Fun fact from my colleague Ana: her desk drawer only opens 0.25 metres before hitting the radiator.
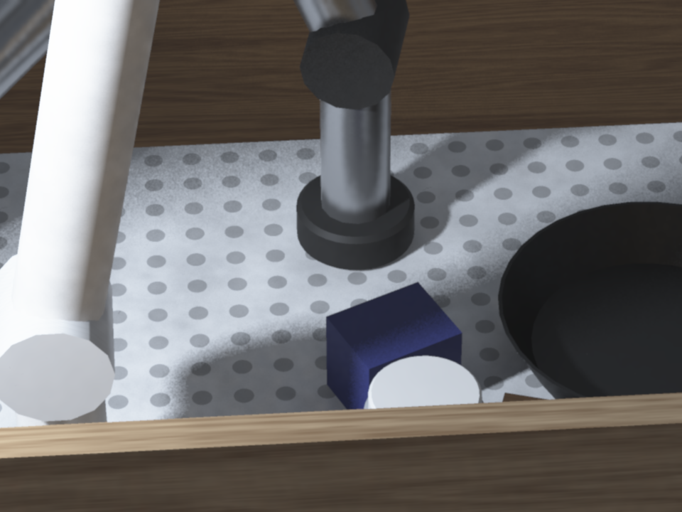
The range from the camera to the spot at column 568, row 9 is 3.78 metres.
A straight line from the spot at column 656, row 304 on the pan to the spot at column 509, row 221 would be 0.15 metres long.
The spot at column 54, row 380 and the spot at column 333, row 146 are 0.38 metres apart.
